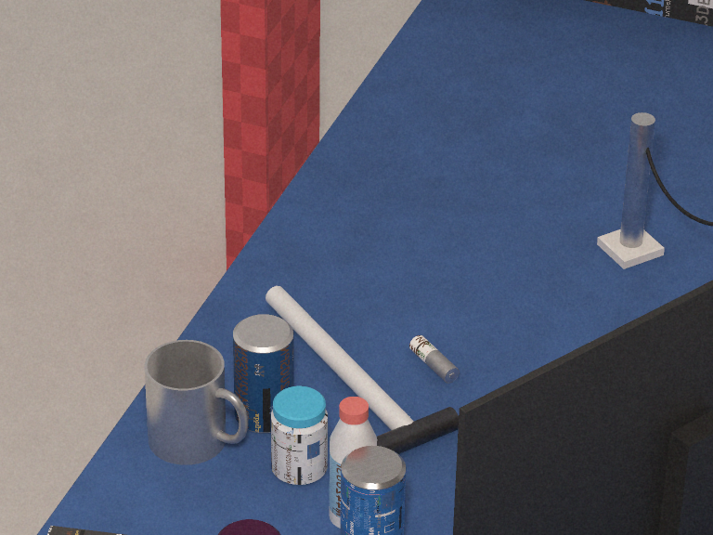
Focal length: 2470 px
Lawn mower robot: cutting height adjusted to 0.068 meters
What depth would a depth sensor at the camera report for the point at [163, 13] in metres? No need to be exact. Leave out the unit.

5

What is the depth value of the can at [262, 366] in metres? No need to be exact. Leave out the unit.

2.7

